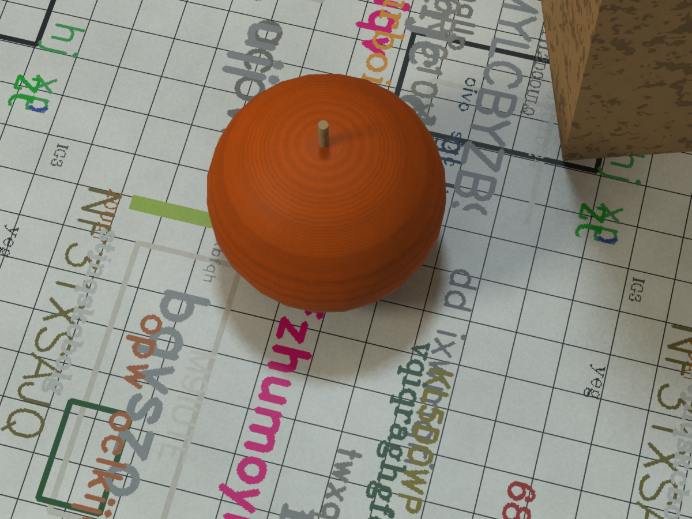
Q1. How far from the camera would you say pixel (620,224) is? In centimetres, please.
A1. 47.5 centimetres

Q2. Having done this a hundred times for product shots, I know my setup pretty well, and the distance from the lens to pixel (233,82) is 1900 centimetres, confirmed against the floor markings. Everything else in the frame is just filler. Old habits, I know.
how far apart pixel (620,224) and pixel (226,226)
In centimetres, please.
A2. 11.4 centimetres

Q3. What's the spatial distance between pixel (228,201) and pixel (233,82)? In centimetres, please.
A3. 7.4 centimetres

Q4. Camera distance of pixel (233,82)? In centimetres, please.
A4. About 49.4 centimetres, going by the photo. Is 1900 centimetres a typo?

